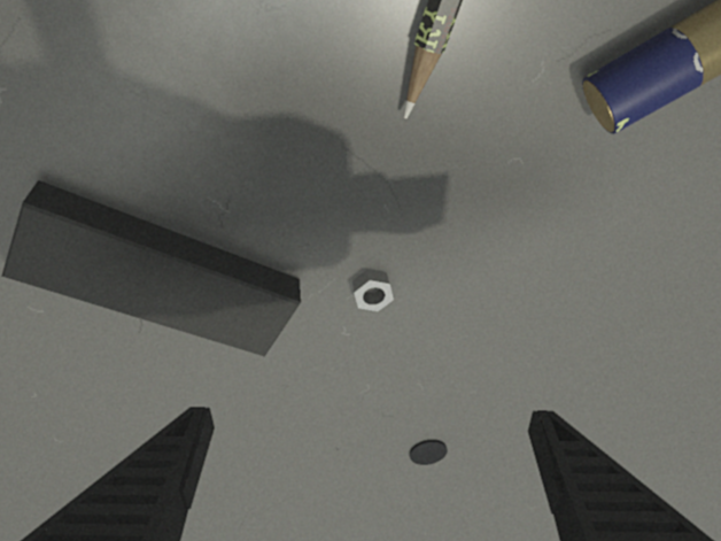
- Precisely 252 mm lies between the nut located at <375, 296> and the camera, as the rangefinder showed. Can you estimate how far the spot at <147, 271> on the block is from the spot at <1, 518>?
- 230 mm
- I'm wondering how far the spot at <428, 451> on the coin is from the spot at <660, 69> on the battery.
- 242 mm
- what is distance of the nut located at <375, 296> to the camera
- 252 mm
